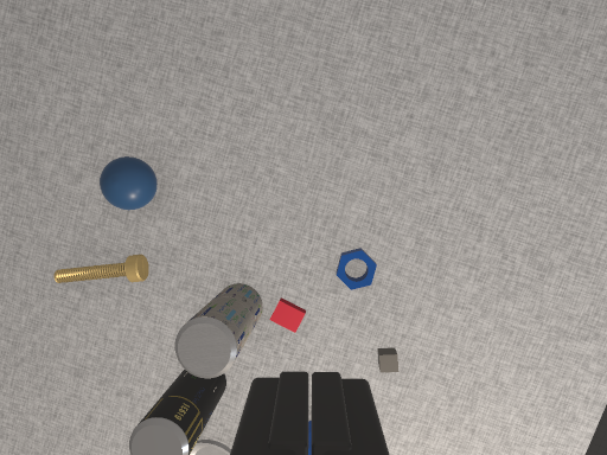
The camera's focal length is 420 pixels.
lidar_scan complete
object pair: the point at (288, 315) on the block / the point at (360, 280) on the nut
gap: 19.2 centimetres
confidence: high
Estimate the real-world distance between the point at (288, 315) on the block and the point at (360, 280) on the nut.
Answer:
From the point at (288, 315) on the block to the point at (360, 280) on the nut it is 19.2 centimetres.
